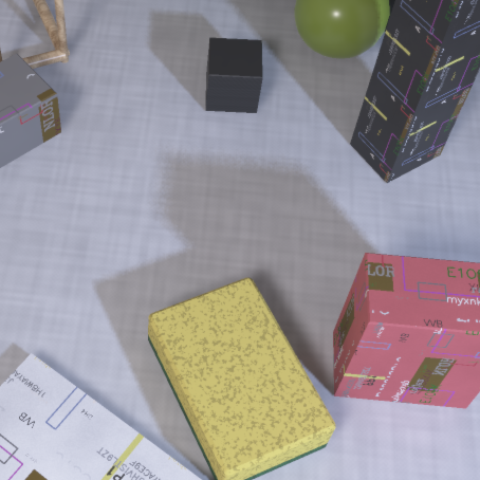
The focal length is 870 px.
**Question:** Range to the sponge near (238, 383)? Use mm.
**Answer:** Roughly 451 mm from the viewpoint.

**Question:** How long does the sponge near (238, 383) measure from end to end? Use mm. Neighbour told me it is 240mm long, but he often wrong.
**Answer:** 100 mm.

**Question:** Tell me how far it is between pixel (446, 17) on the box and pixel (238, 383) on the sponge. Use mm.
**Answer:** 215 mm

